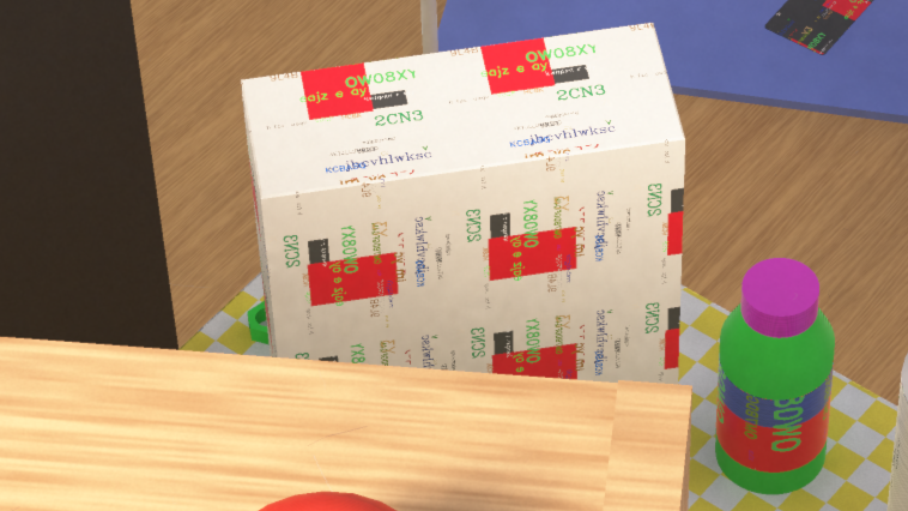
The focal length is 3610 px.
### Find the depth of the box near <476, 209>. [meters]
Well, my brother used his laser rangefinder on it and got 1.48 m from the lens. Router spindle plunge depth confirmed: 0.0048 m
1.48

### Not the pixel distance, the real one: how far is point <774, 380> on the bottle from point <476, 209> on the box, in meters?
0.18

